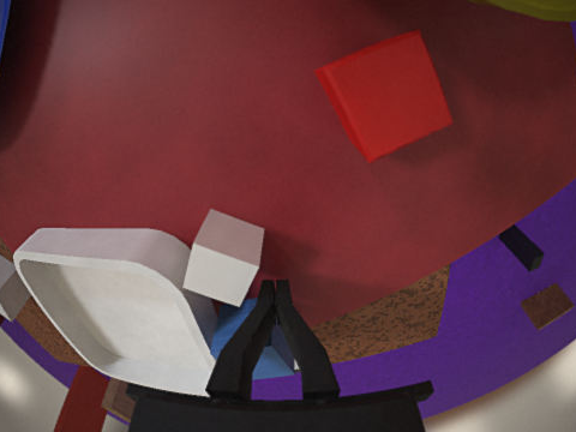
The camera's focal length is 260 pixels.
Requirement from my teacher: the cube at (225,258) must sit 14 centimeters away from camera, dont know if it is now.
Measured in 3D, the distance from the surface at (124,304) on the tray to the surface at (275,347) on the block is 12 centimeters.
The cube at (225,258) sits 10 centimeters from the camera.
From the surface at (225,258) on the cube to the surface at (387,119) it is 8 centimeters.
